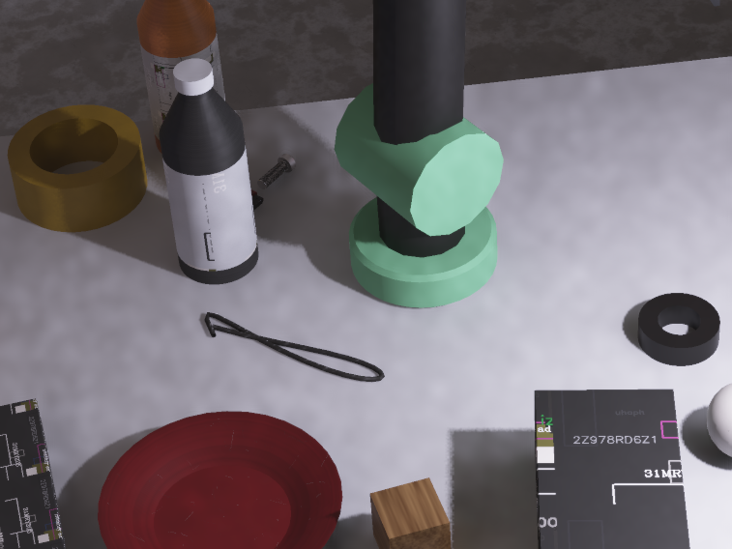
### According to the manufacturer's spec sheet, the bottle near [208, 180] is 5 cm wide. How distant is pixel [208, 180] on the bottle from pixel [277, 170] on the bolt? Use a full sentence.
The 3D distance between pixel [277, 170] on the bolt and pixel [208, 180] on the bottle comes to 13 cm.

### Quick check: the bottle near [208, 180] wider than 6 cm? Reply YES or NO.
NO

